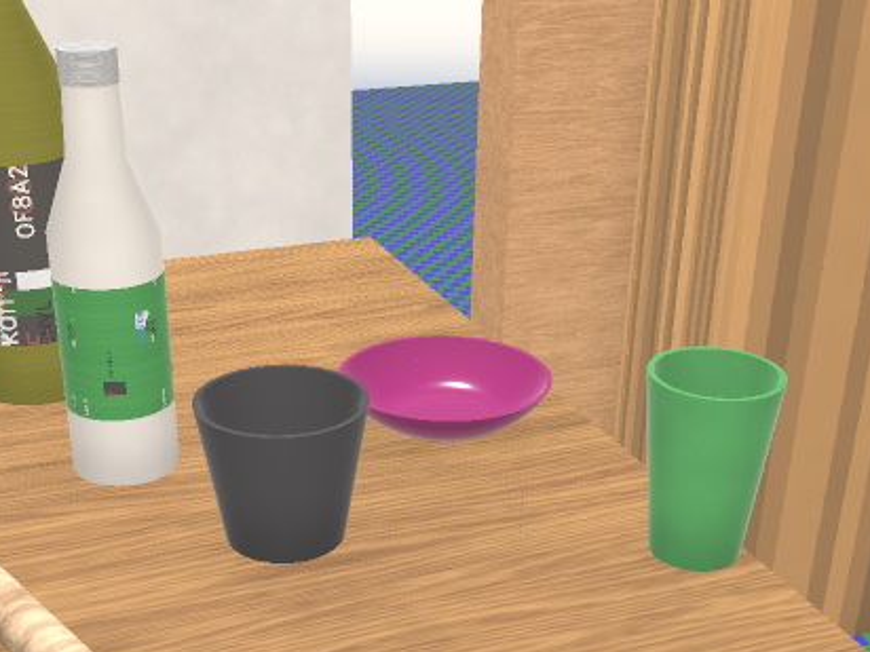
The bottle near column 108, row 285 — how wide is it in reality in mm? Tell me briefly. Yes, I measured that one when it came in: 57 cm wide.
It looks closer to 57 mm, so I'd double-check that 57 cm.
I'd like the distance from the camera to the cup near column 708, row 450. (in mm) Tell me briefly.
I'd say 650 mm.
